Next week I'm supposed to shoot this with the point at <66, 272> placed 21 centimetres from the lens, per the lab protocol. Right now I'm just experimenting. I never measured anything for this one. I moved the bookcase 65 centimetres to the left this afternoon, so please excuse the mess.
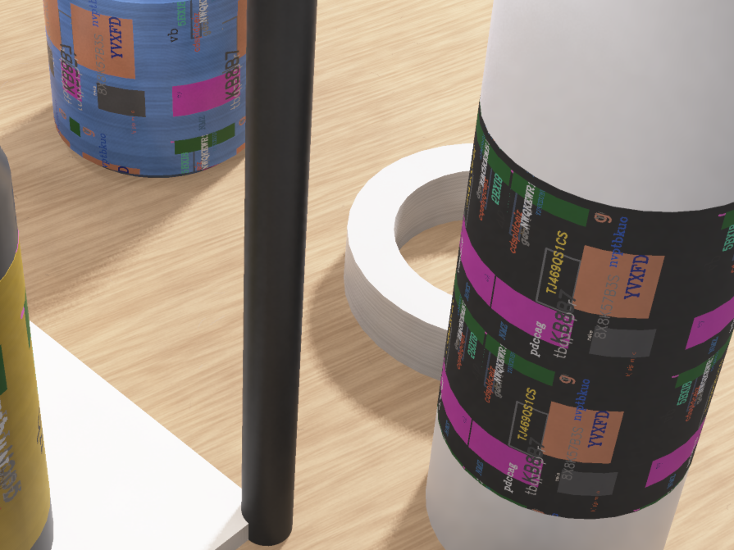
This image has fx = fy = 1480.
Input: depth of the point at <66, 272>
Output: Approximately 53.3 centimetres.
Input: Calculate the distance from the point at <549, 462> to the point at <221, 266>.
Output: Somewhere around 18.3 centimetres.
